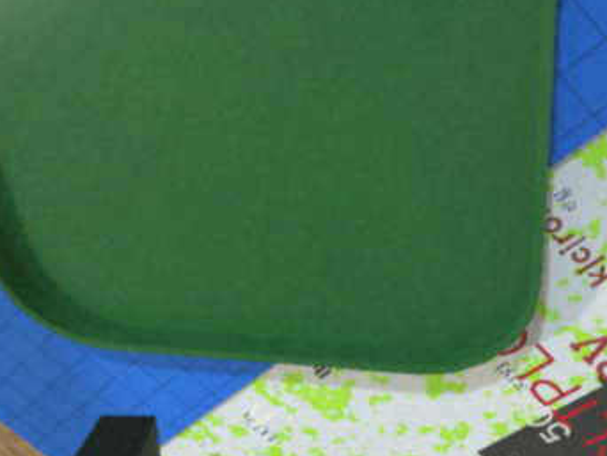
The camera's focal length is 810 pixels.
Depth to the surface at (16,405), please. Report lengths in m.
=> 0.317 m.
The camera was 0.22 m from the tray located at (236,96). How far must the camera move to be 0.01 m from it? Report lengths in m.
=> That comes to 0.21 m.
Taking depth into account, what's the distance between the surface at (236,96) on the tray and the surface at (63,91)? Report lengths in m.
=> It comes to 0.052 m.
